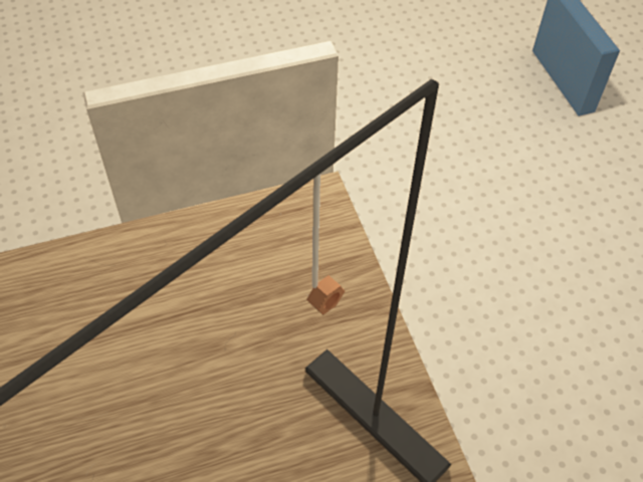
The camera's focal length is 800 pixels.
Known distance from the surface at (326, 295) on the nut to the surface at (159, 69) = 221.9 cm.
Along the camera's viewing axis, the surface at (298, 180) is 42.5 cm out.
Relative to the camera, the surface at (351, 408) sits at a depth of 86.4 cm.
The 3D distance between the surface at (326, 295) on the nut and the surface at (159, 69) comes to 221.9 cm.
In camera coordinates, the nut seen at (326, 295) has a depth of 52.5 cm.
